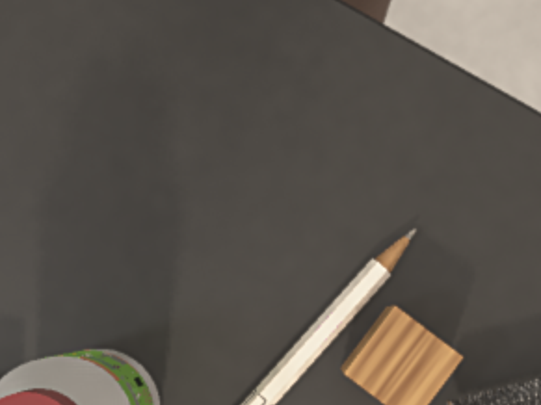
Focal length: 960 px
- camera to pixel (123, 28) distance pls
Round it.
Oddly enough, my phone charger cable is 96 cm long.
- Roughly 36 cm.
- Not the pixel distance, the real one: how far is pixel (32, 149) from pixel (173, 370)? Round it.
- Roughly 10 cm.
